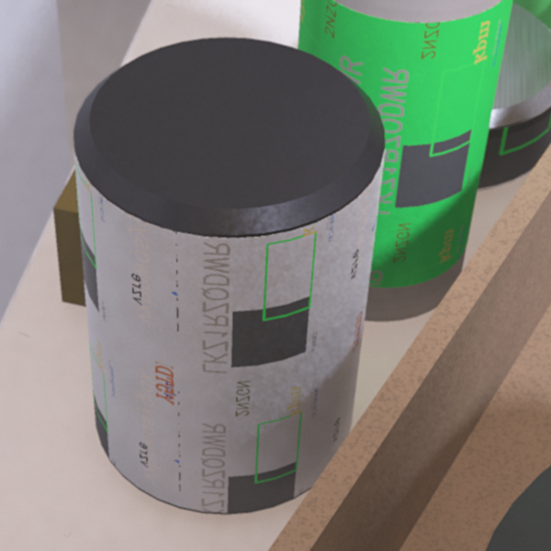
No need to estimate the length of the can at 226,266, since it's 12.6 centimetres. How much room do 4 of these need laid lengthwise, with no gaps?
It works out to 50.4 centimetres.

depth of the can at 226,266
30.6 centimetres from the camera.

